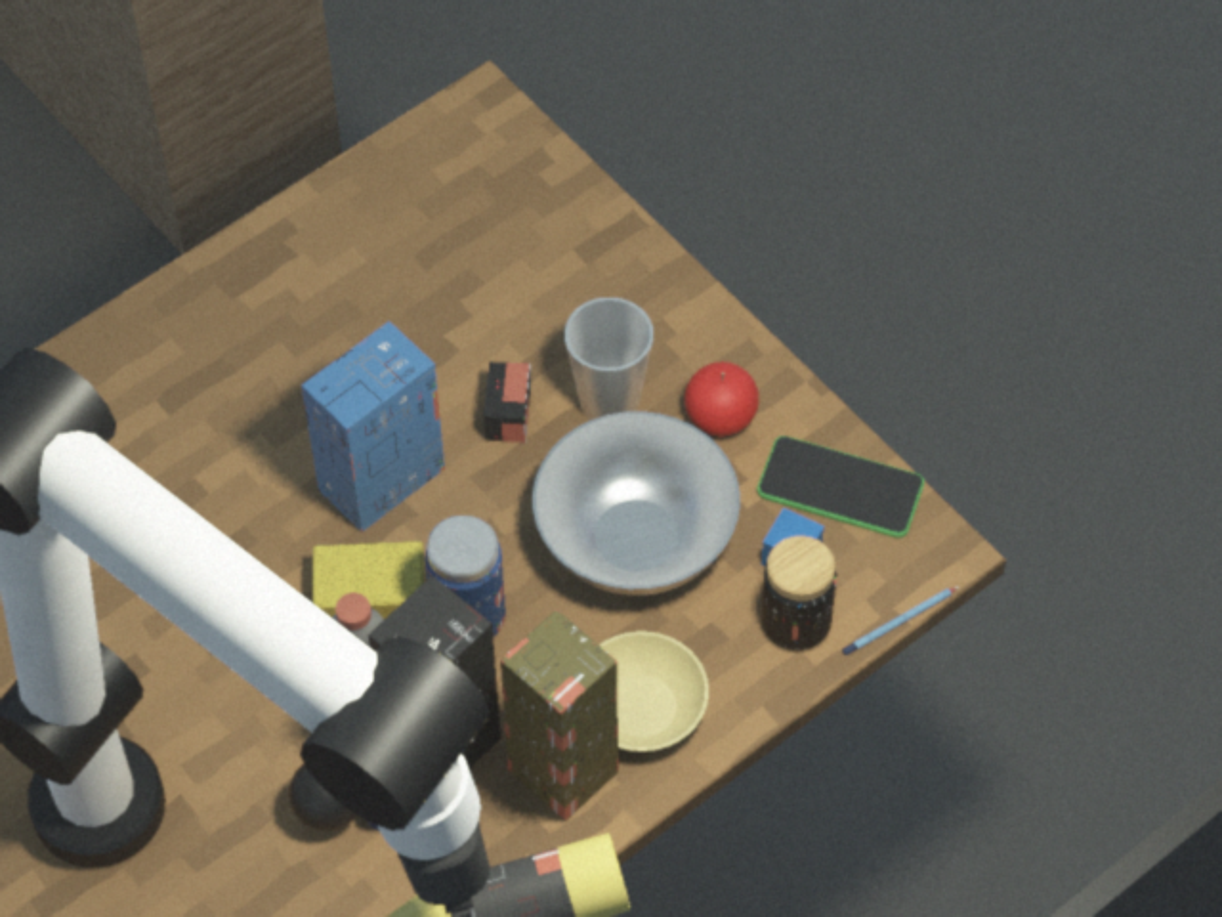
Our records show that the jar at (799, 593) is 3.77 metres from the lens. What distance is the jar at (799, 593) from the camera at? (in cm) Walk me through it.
Depth = 377.0 cm (from the question)
Answer: 377.0 cm
